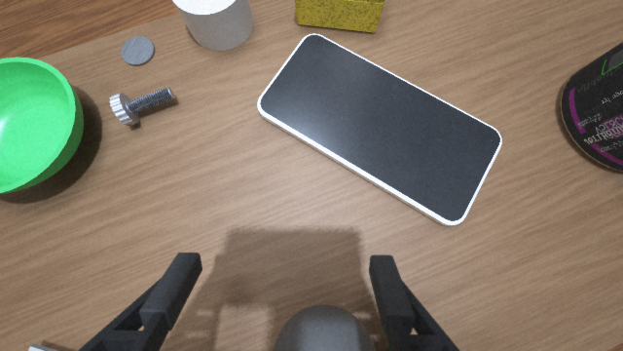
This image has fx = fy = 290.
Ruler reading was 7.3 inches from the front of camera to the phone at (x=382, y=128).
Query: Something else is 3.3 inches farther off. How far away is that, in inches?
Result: 10.6 inches
